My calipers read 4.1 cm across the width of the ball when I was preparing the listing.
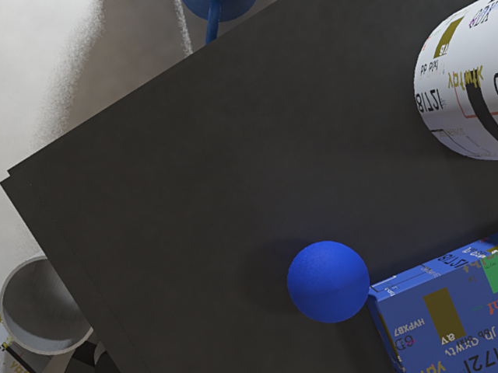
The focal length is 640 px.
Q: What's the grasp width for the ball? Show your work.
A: Actual span: about 4.1 cm (from the question)
So the width is 4.1 cm.
